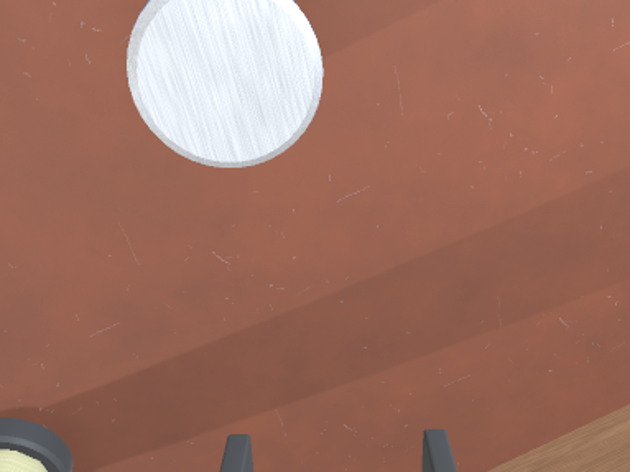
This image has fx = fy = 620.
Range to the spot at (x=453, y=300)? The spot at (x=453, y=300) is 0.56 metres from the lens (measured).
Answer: 0.56 metres, as you mentioned.
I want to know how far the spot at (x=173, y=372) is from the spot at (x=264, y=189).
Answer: I get 0.195 metres.
